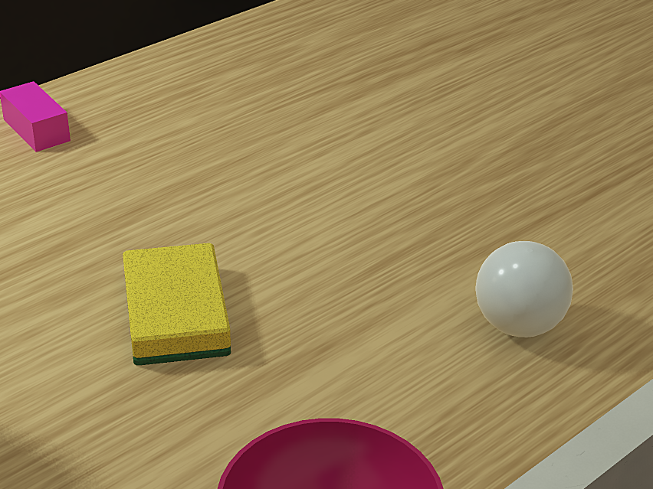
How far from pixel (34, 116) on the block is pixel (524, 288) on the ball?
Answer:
Somewhere around 45 cm.
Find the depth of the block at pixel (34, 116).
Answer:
It's about 104.1 cm away.
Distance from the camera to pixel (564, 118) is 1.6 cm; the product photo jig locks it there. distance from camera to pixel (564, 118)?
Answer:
About 111.5 cm, going by the photo. Is 1.6 cm a typo?
